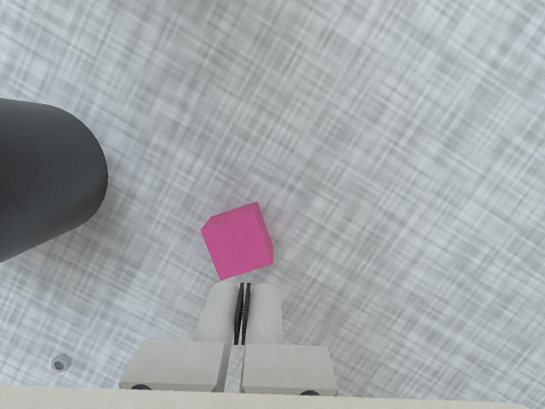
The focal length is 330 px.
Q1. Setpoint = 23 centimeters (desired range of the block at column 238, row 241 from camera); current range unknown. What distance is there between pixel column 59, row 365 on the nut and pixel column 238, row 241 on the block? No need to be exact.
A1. 15 centimeters

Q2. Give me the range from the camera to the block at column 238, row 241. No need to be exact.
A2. 17 centimeters

